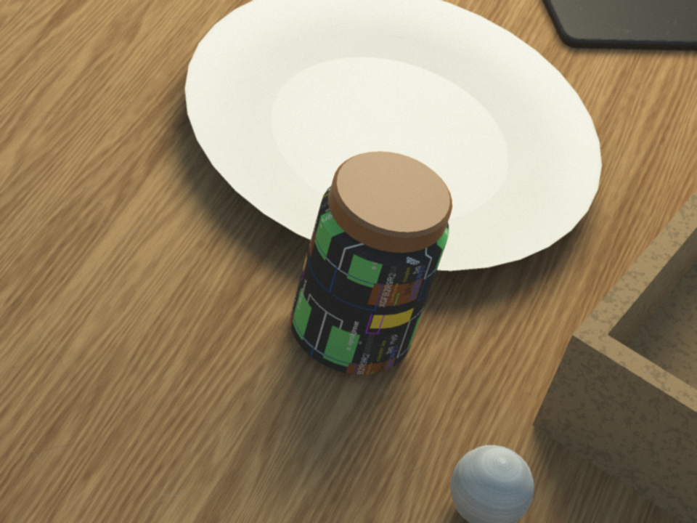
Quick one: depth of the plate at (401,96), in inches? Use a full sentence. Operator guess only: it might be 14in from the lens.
Relative to the camera, the plate at (401,96) sits at a depth of 44.4in.
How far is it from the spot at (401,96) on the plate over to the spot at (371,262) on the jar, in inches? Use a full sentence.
A string stretched from the spot at (401,96) on the plate to the spot at (371,262) on the jar would measure 10.3in.
